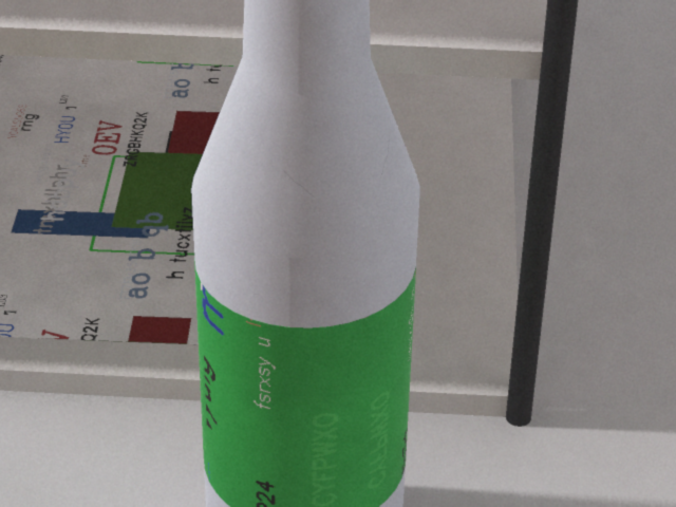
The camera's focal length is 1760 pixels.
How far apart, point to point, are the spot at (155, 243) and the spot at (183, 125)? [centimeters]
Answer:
7.9 cm.
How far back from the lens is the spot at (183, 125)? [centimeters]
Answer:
71.5 cm.
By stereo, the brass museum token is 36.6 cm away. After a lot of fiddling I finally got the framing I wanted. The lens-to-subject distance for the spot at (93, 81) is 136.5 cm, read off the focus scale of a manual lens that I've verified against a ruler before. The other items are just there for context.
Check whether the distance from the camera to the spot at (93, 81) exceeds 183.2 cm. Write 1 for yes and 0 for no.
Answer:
0
